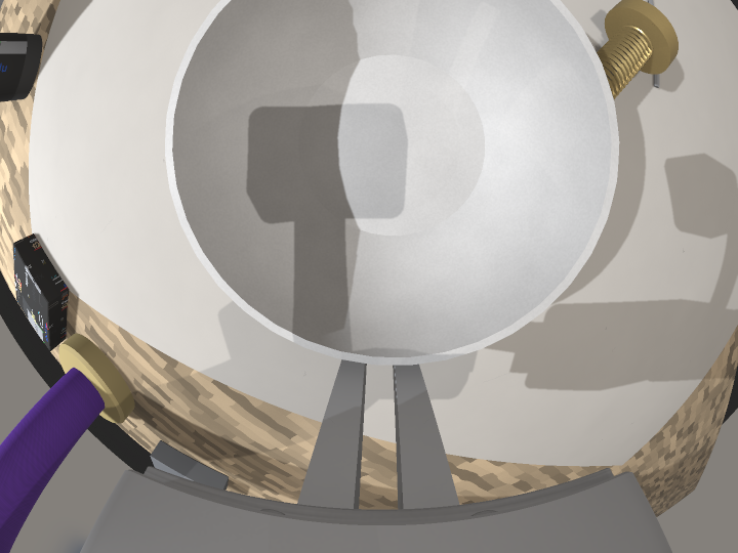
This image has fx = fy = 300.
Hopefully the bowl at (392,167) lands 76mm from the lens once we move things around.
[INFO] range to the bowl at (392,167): 96mm
